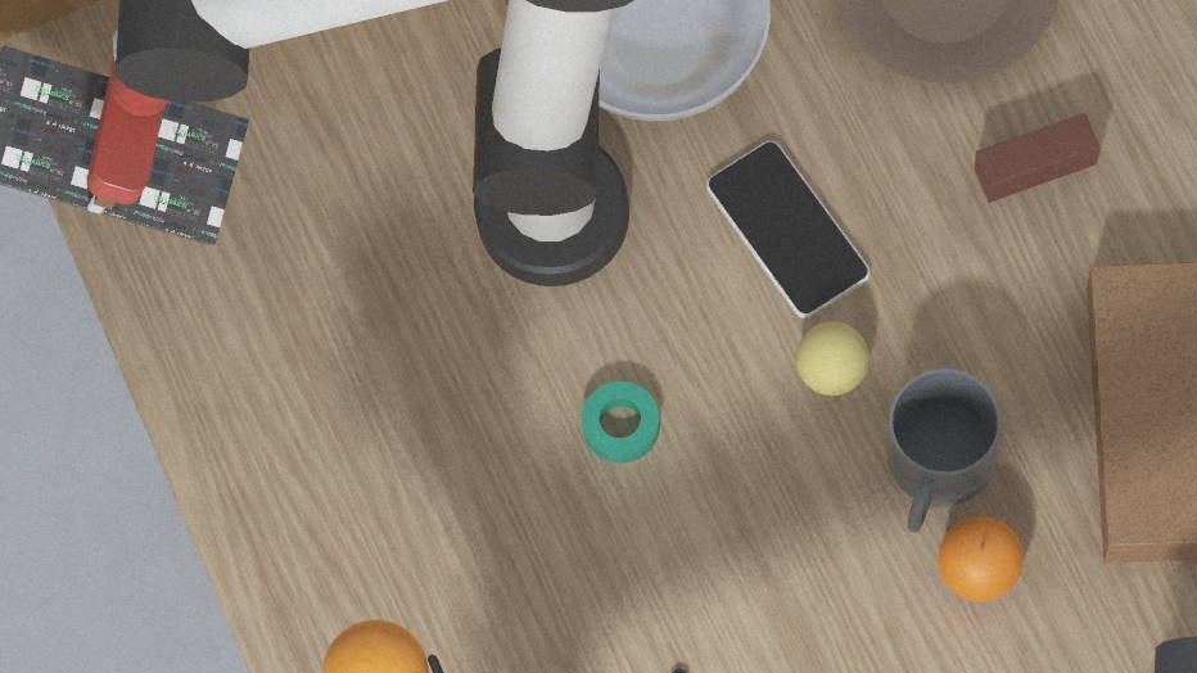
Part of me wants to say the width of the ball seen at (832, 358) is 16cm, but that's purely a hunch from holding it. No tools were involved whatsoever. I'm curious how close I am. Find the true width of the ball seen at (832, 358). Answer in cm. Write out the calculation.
Distance from the camera ≈ 275.3 cm
Endpoints: (796, 358), (868, 358)
Size in the image = 868 − 796 = 72 px
Focal length ≈ 3610 px
Physical size = distance from the camera × size in the image / focal length = 275.3 × 72 / 3610 = 5.5 cm
